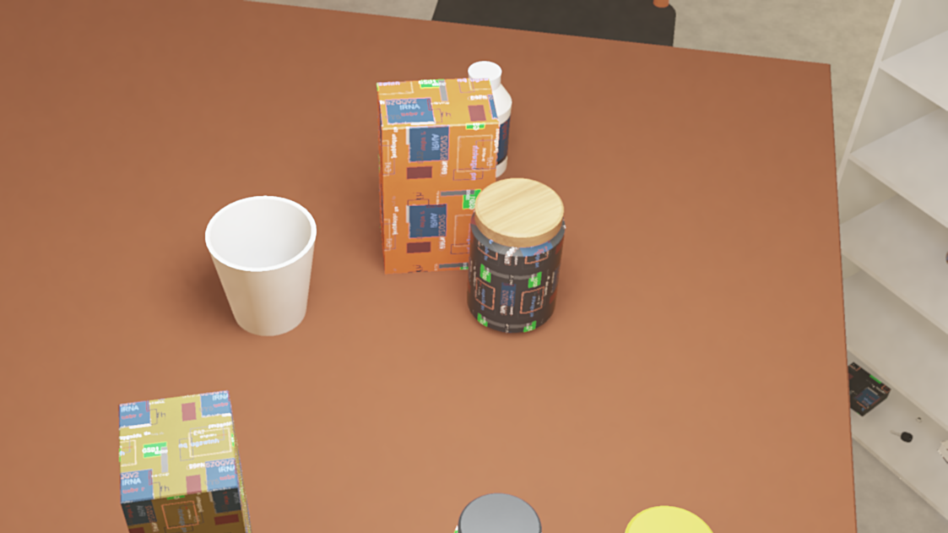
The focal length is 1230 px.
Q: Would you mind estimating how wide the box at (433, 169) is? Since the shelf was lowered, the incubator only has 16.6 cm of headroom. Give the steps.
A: Distance ≈ 103.4 cm
Edge pixels: (379, 177), (494, 174)
Size in pixels = sqrt((494 - 379)^2 + (177 - 174)^2) = 115 px
True size = distance * size in pixels / focal length = 103.4 * 115 / 1230 = 9.7 cm
